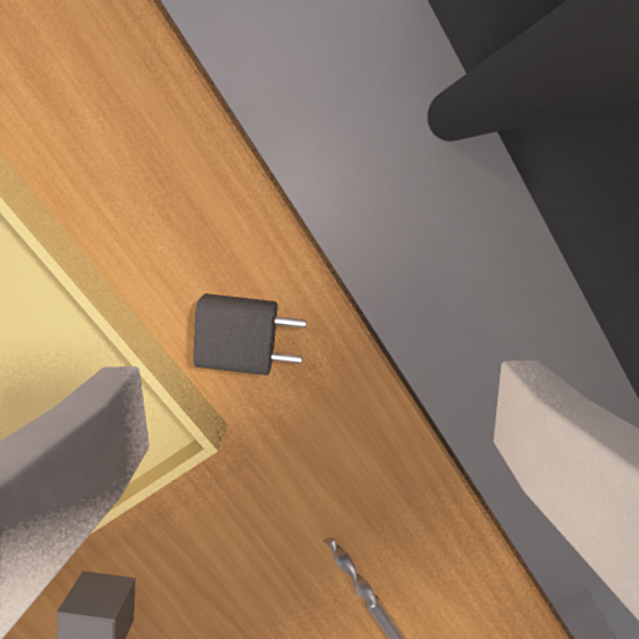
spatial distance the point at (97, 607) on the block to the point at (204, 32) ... 920 mm
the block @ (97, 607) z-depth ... 292 mm
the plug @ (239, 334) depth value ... 246 mm
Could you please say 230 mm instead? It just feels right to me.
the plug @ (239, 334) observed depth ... 246 mm
